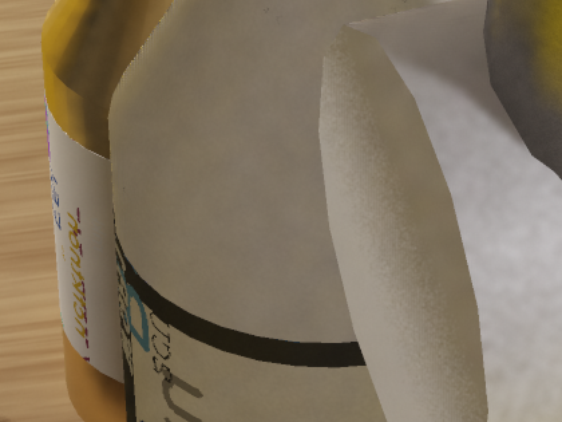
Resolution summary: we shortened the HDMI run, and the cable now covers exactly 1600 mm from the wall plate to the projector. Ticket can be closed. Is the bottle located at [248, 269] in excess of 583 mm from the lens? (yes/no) Yes.
